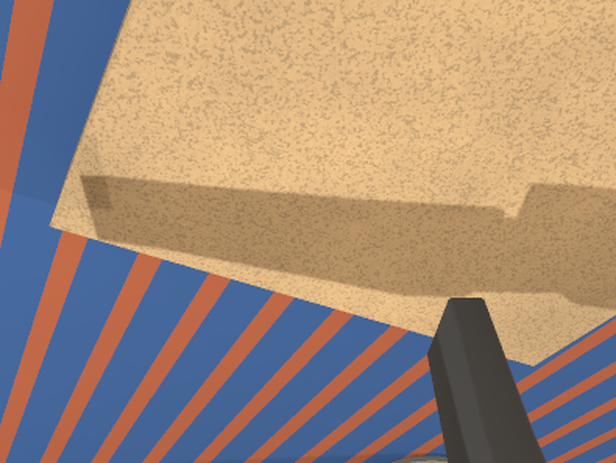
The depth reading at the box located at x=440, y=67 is 12 centimeters.
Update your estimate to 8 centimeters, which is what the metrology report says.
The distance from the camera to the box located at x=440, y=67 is 8 centimeters.
